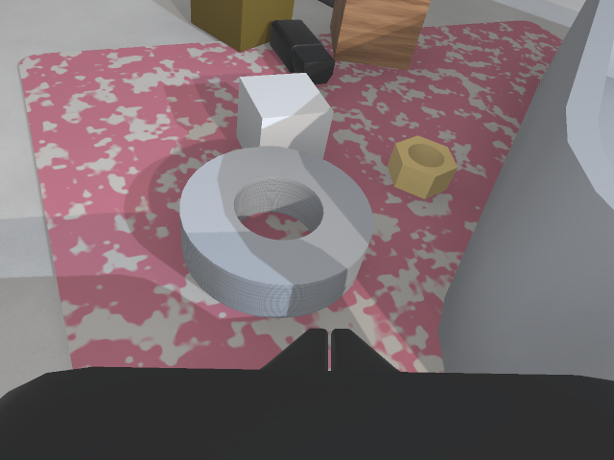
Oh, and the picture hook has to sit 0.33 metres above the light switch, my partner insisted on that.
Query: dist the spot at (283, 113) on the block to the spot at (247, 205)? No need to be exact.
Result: 0.04 metres
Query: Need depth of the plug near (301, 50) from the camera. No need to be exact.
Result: 0.26 metres
